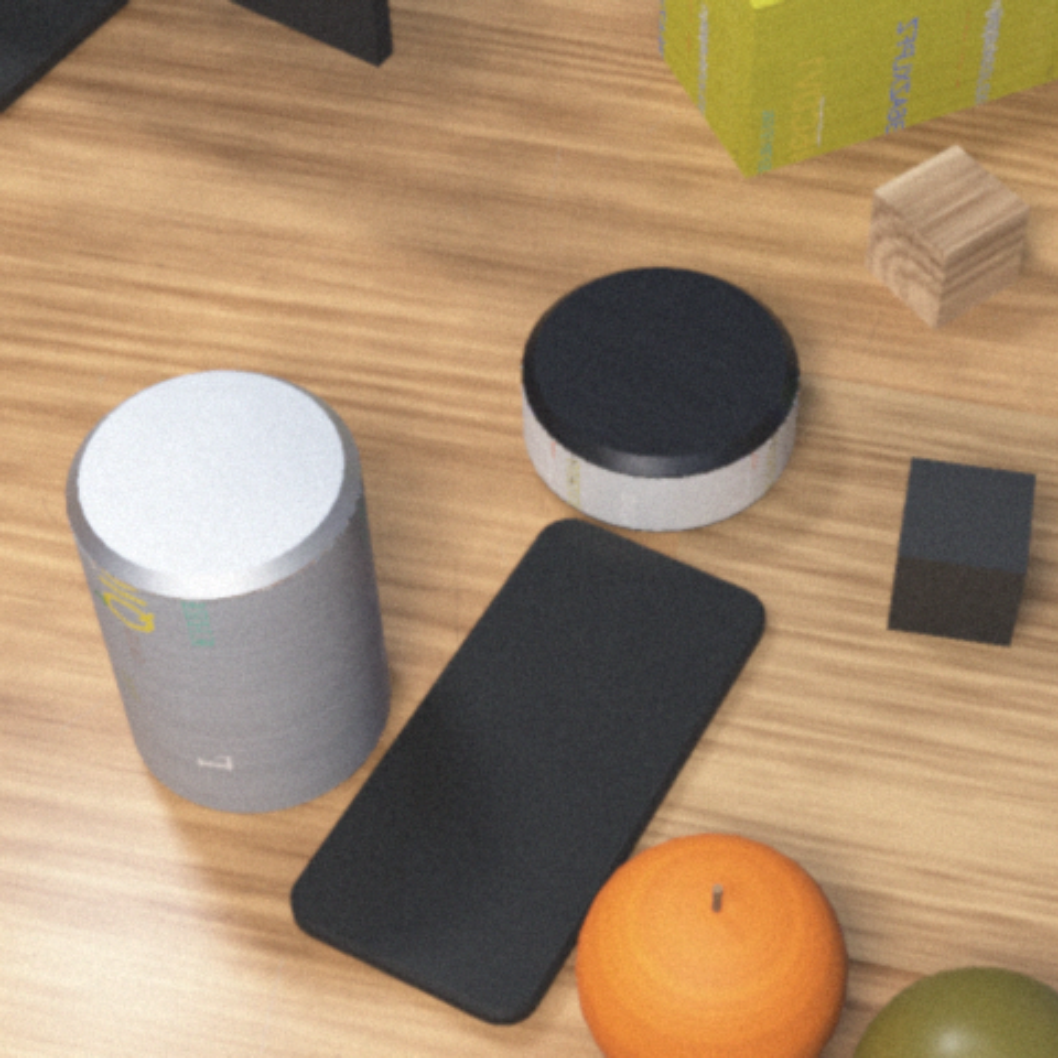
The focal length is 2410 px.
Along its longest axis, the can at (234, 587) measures 125 mm.
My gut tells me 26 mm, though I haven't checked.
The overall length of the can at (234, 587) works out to 125 mm.
